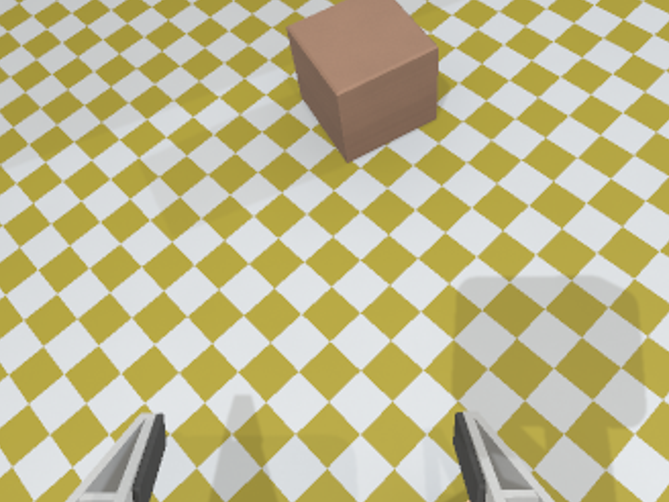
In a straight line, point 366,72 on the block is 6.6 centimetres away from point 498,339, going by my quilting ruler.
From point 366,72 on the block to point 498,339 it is 6.6 centimetres.
